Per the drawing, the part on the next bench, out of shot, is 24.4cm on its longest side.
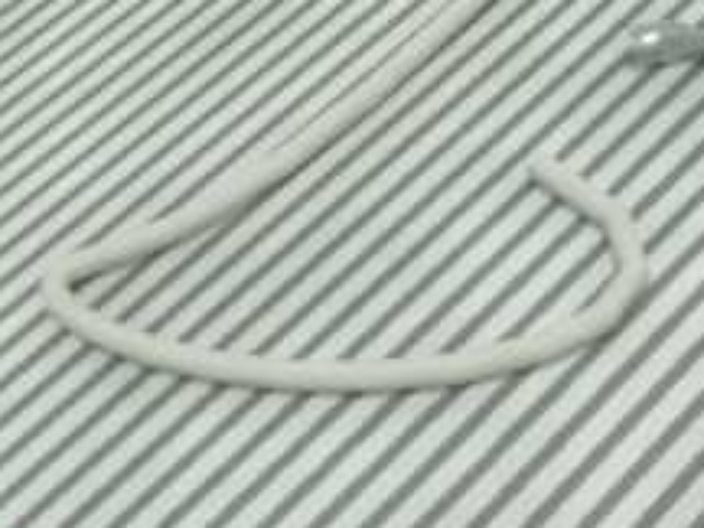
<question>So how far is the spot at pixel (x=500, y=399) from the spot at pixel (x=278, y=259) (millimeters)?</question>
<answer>65</answer>
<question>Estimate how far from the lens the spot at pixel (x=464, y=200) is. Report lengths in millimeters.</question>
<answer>294</answer>
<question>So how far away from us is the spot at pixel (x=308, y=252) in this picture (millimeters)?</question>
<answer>292</answer>
